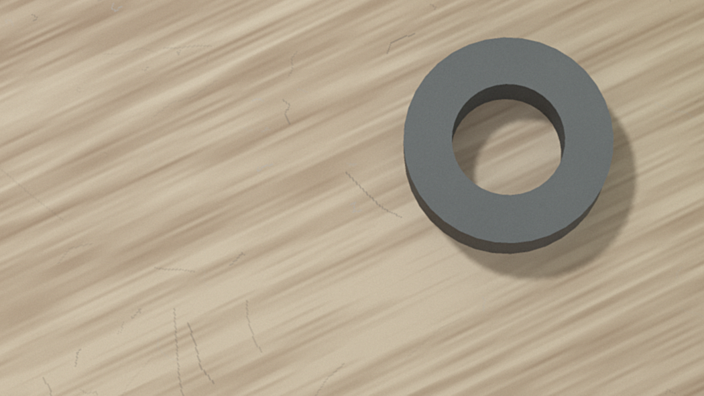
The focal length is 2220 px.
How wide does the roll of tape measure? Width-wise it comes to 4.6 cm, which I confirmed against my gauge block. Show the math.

True size ≈ 4.6 cm (as stated)
There's nothing to calculate: the width is 4.6 cm.
